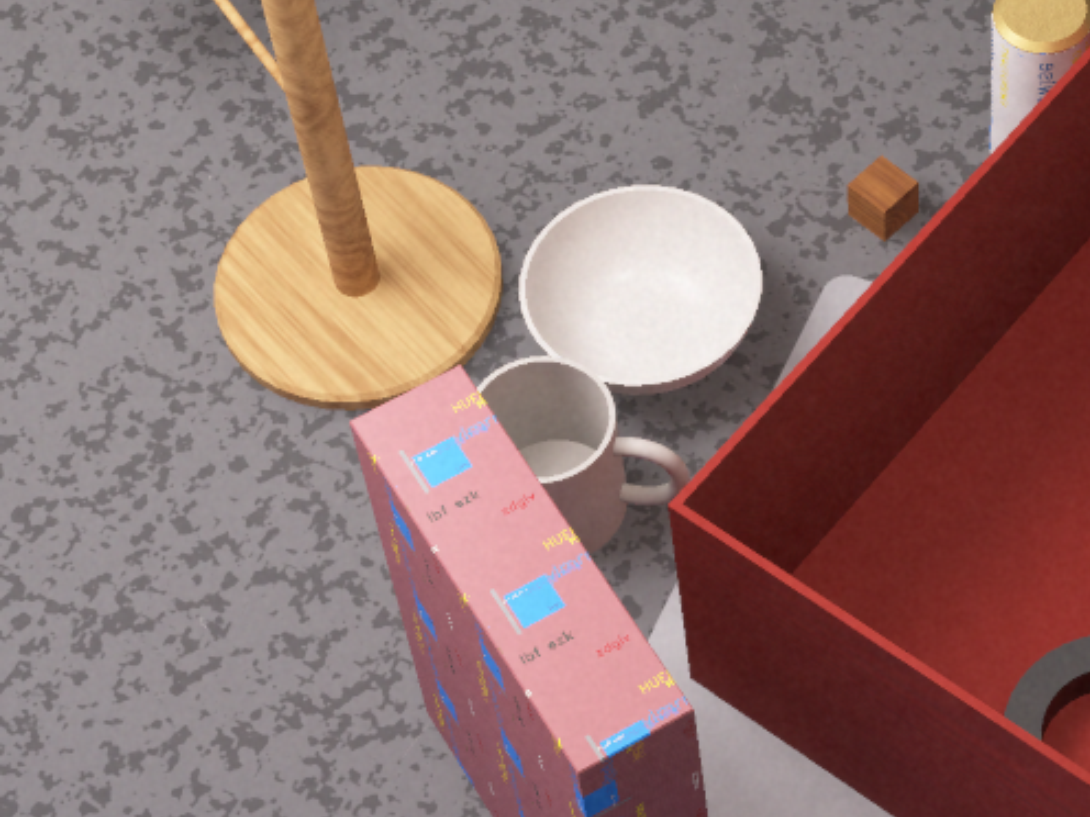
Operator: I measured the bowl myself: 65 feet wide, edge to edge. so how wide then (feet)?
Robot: About 0.4 feet, going by the photo. Is 65 feet a typo?
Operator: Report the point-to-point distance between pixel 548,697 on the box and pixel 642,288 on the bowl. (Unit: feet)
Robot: Roughly 1.6 feet in a straight line.
